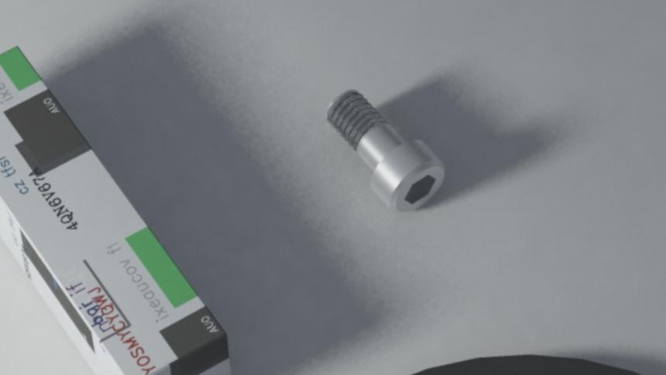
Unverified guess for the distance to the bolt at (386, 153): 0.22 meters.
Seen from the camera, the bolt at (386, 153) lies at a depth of 1.31 meters.
